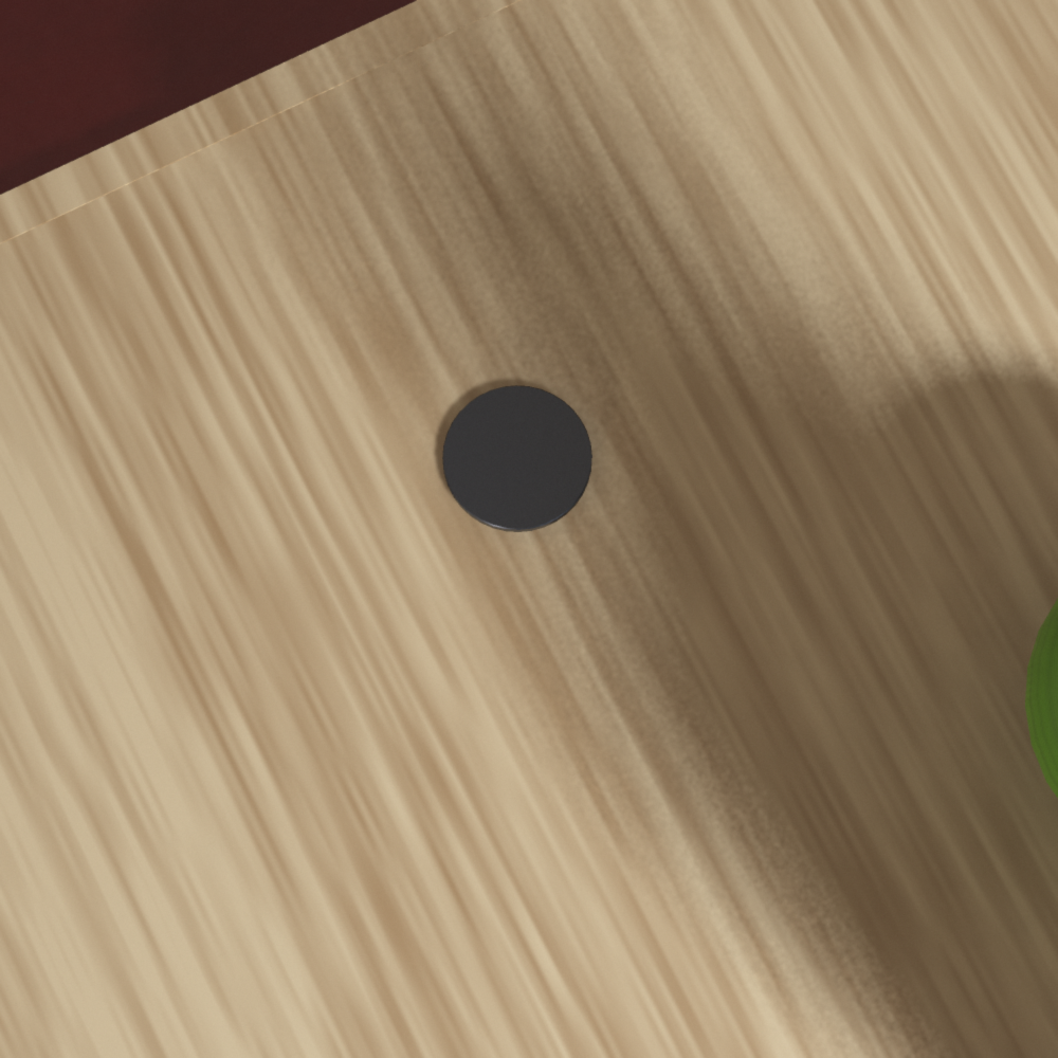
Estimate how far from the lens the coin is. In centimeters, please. 50.4 cm
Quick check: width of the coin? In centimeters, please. 2.5 cm
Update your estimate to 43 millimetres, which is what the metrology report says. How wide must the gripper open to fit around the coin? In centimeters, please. 4.3 cm
